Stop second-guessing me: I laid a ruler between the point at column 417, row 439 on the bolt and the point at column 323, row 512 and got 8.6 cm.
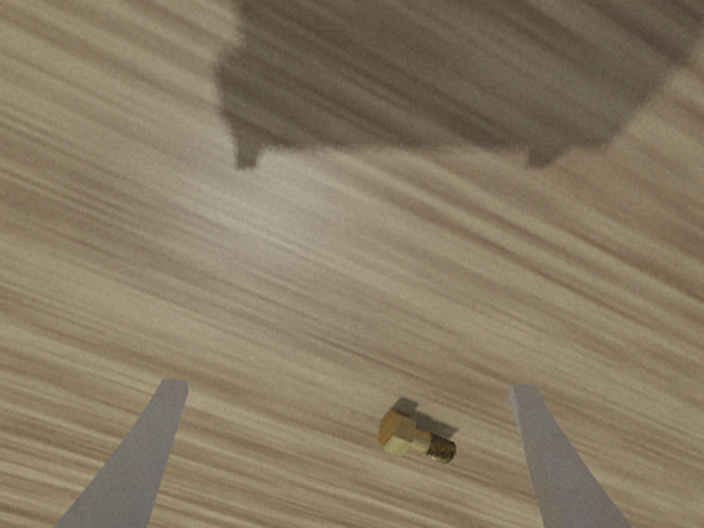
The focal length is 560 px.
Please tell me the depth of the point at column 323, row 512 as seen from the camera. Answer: about 30.9 cm
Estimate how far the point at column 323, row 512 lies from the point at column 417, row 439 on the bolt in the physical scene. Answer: 8.6 cm
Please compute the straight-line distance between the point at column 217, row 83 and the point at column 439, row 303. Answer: about 12.4 cm
